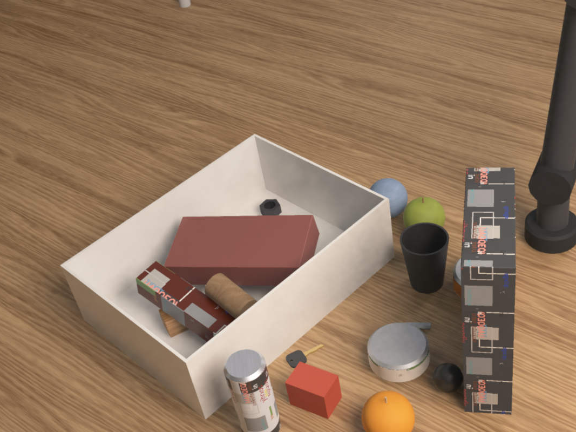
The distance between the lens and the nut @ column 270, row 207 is 149.7 centimeters.
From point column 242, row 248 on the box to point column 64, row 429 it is 36.1 centimeters.
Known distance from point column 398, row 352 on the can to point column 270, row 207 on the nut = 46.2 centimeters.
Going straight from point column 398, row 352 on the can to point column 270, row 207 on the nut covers 46.2 centimeters.
